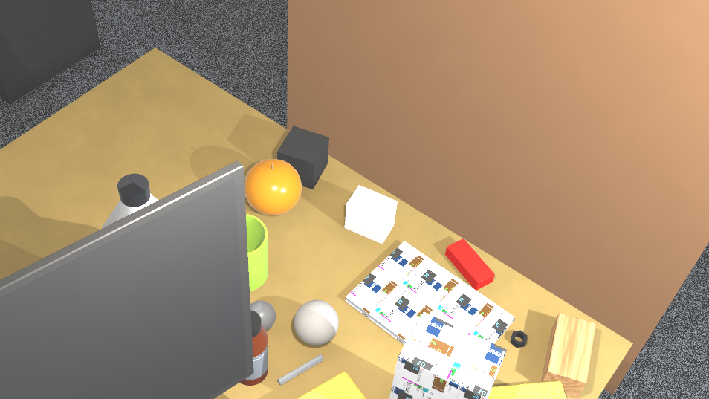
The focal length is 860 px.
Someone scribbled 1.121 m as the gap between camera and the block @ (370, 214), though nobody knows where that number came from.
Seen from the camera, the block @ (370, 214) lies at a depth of 1.18 m.
